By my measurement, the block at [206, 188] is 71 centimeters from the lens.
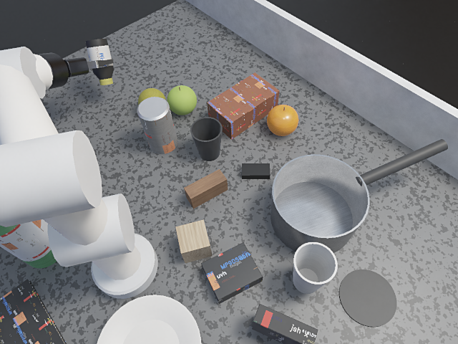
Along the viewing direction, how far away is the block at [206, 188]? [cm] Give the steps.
Distance = 71.0 cm (given)
No estimate is needed, so the answer is 71.0 cm.
